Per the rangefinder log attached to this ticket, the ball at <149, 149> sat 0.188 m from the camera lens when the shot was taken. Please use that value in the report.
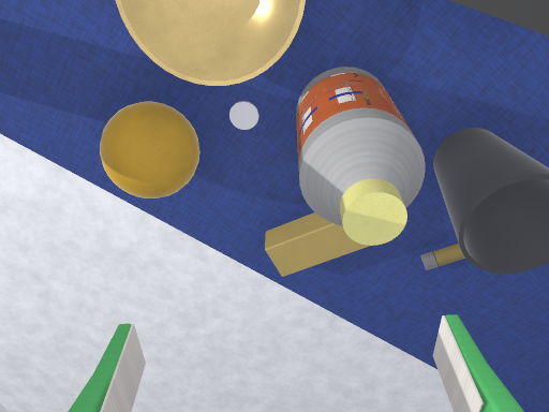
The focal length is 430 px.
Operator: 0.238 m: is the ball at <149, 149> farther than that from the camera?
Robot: no
